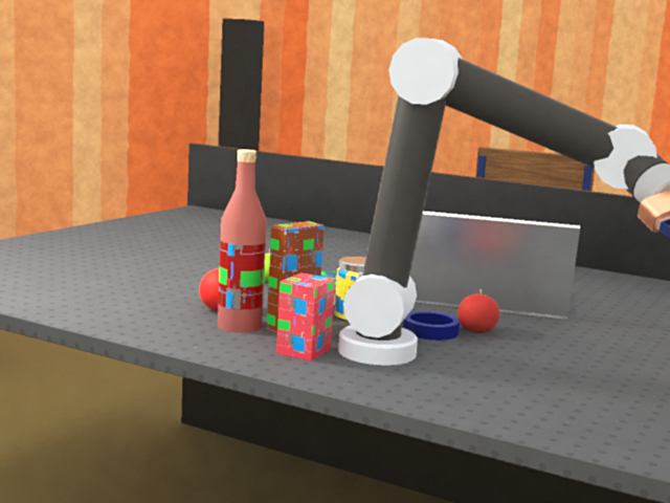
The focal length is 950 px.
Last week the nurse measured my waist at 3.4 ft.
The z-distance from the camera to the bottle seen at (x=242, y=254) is 5.1 ft.
